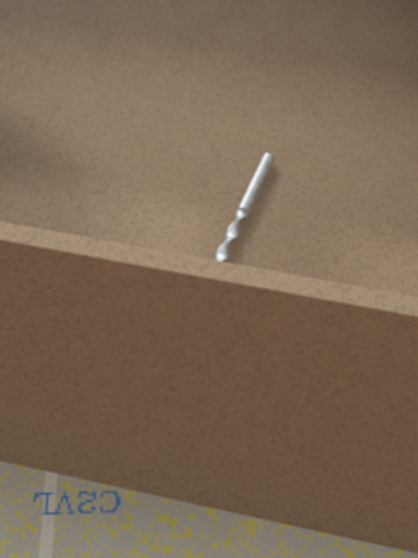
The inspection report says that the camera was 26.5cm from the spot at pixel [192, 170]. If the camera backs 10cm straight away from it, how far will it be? 36.5cm.
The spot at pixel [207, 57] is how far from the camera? 30.4cm.
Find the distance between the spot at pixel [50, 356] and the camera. 17.4cm.
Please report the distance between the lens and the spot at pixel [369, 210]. 25.6cm.
